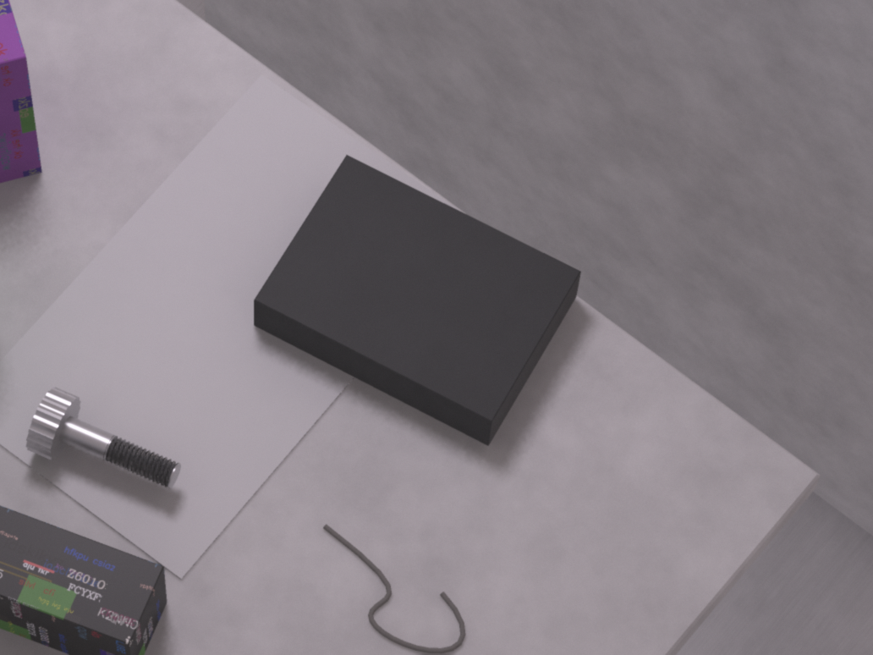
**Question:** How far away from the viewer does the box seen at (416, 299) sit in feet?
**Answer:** 7.5 ft

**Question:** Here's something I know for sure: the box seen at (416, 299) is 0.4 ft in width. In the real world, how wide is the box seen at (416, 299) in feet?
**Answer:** 0.4 ft

